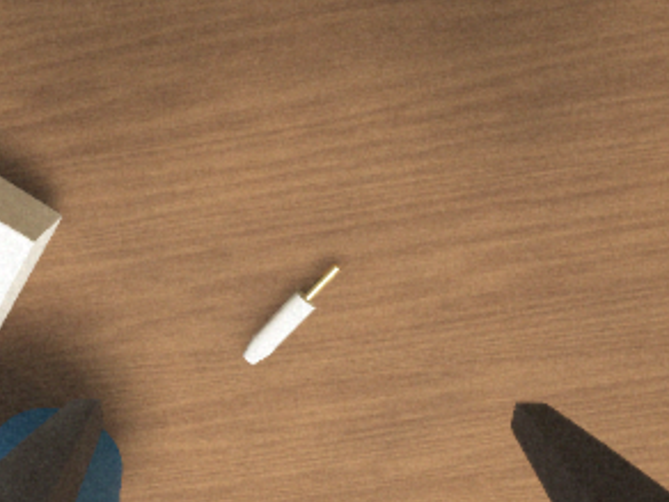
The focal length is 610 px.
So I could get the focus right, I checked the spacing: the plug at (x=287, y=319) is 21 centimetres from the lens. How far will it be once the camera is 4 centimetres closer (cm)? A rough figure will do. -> 17
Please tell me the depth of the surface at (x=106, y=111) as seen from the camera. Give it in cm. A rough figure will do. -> 19
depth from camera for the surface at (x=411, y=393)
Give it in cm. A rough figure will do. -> 24
